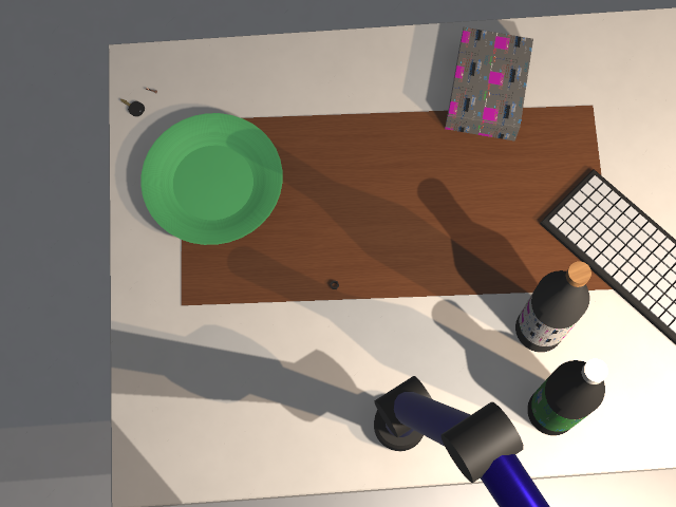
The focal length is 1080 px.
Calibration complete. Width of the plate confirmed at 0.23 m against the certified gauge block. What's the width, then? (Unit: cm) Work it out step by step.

Real size ≈ 23.0 cm (given)
So the width is 23.0 cm.
